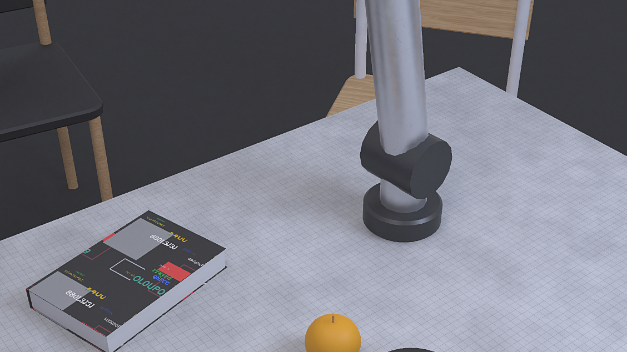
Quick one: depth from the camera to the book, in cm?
I'd estimate 111.1 cm.
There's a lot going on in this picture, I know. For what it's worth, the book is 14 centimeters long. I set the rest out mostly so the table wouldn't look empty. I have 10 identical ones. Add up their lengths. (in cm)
That comes to 140 cm.
